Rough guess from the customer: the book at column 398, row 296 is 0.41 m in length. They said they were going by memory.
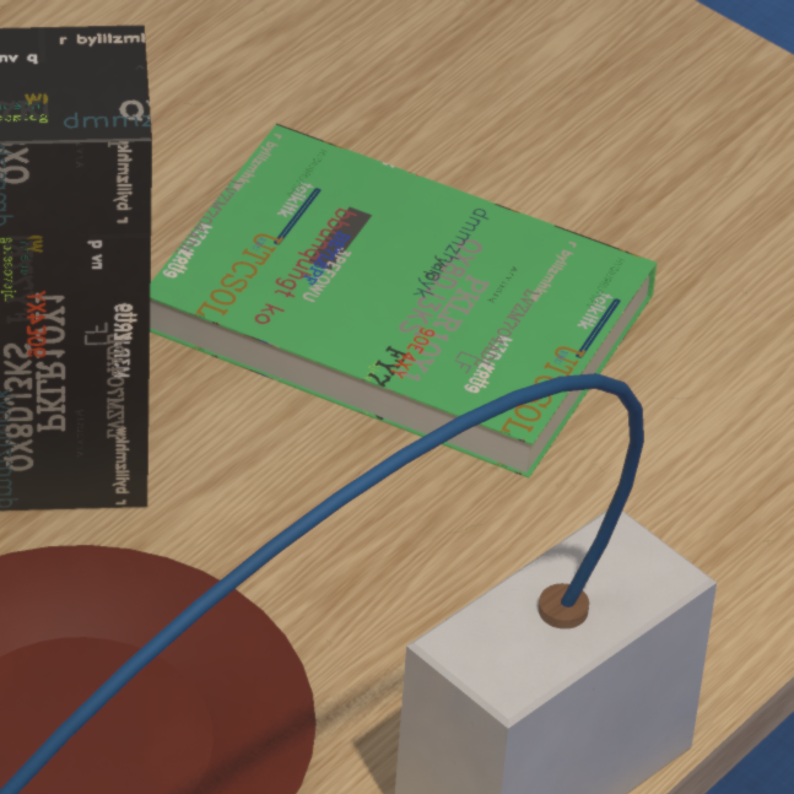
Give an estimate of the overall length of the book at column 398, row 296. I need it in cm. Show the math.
Distance ≈ 193.9 cm
Opposite edges: (197, 224), (600, 371)
Span in the image = √((600 − 197)² + (371 − 224)²) = 429 px
Focal length ≈ 4420 px
Actual span = distance × span in the image ÷ focal length = 193.9 × 429 ÷ 4420 = 18.8 cm
